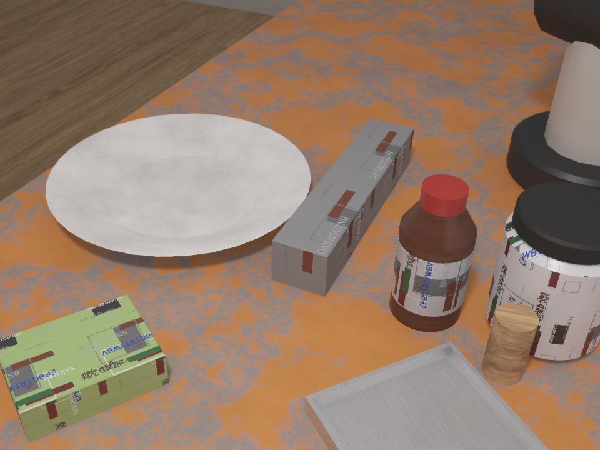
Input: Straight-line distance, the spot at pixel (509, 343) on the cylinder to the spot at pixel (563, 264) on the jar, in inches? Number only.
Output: 2.3
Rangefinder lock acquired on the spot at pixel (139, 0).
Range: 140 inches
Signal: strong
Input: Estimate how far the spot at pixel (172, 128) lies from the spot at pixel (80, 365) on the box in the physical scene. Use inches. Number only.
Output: 11.9
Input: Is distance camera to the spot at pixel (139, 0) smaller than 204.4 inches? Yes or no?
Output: Yes
